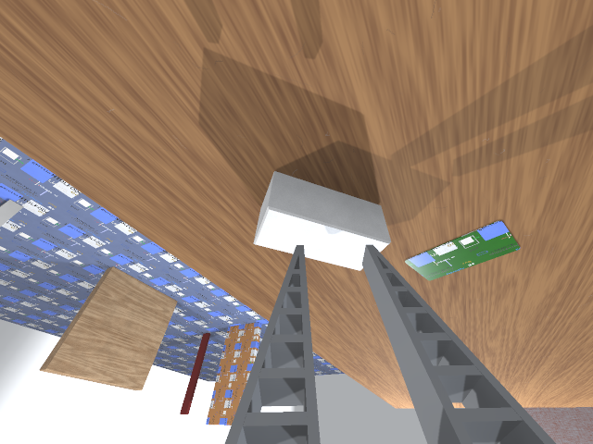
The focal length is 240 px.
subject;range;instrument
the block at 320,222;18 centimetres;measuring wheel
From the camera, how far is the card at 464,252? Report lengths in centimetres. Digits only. 26.8
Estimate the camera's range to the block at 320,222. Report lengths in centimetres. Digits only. 18
